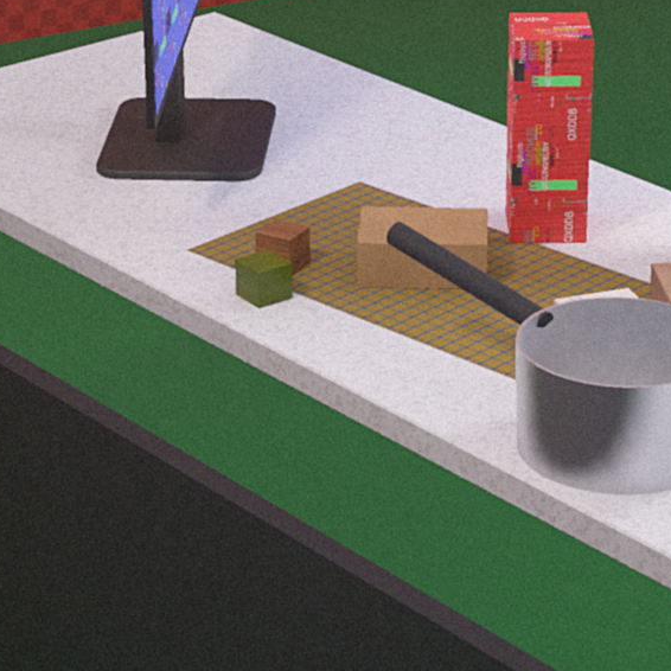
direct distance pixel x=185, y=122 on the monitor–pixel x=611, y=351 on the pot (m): 0.75
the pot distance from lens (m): 2.25
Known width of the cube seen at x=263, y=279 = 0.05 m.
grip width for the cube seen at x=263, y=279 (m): 0.05
